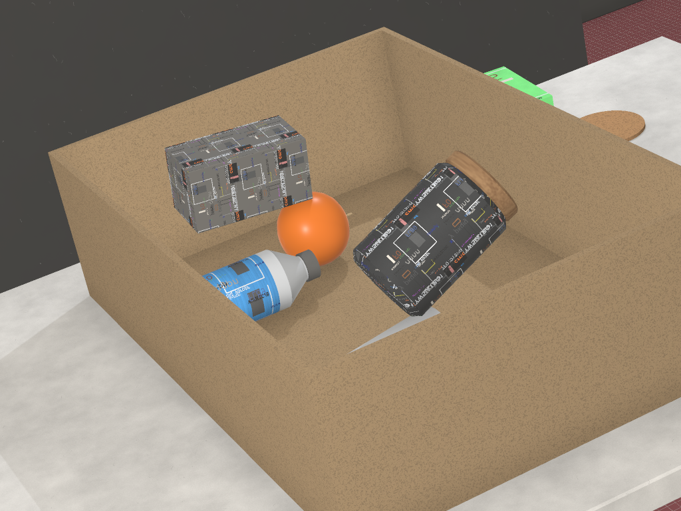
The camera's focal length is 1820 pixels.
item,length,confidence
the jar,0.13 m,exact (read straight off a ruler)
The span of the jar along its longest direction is 0.13 m.
